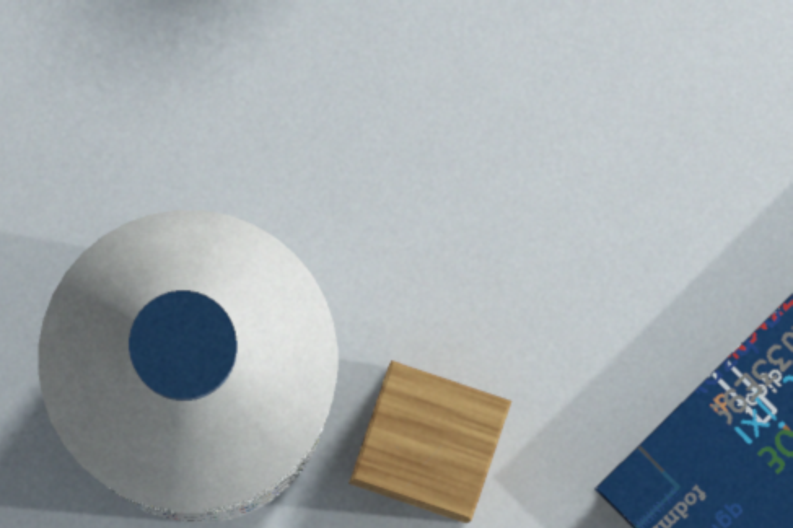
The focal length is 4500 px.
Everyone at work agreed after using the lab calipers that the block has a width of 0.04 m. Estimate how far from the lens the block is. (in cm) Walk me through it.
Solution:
Actual span = 4.0 cm (as stated)
Edge pixels: (370, 422), (491, 462)
Span in the image = √((491 − 370)² + (462 − 422)²) = 127 px
Depth = focal length × actual span / span in the image = 4500 × 4.0 / 127 = 141.7 cm
